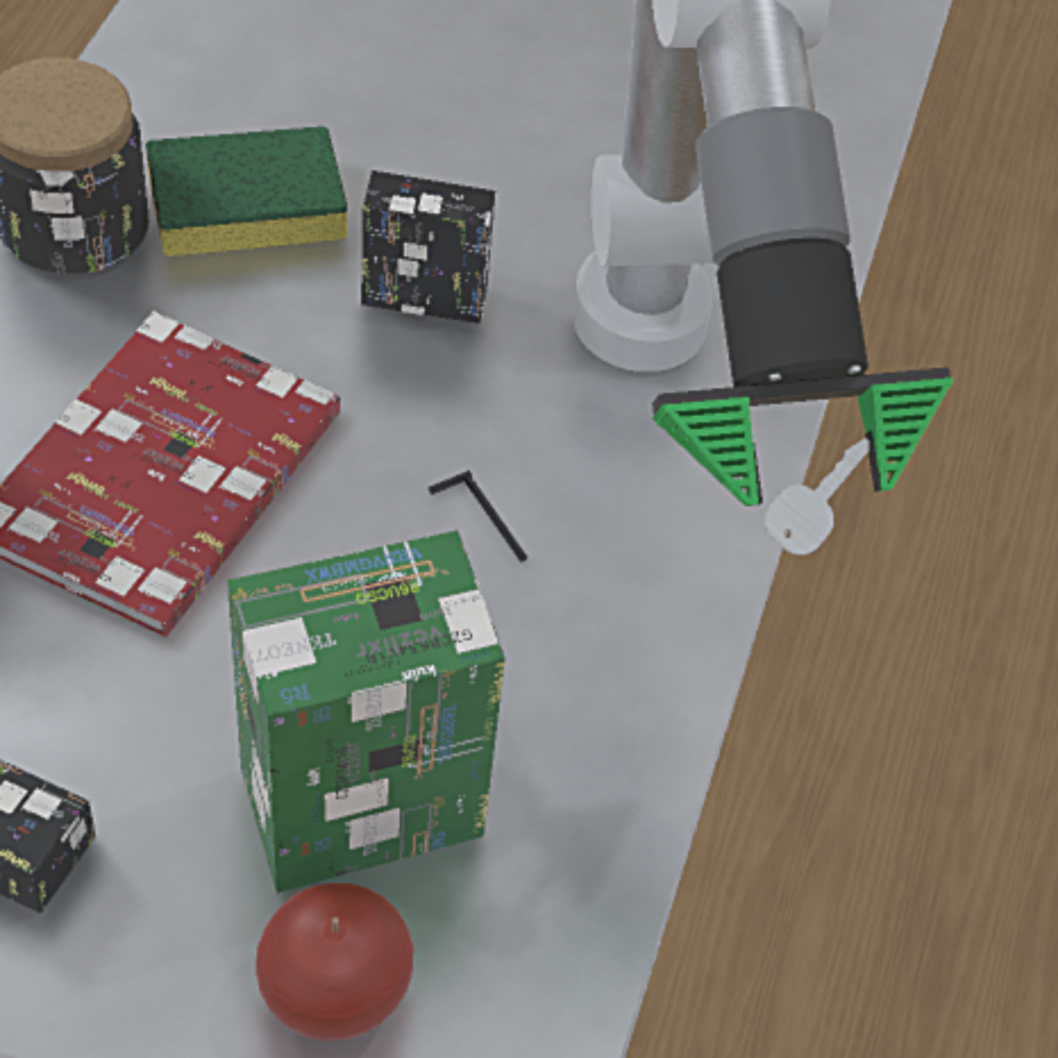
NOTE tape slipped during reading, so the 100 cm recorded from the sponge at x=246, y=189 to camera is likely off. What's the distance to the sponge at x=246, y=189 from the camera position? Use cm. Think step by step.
Actual size ≈ 10.4 cm
Endpoints: (153, 198), (338, 180)
Size in pixels = √((338 - 153)² + (198 - 180)²) = 186 px
Focal length ≈ 2090 px
Depth = focal length · actual size / size in pixels = 2090 · 10.4 / 186 = 116.9 cm
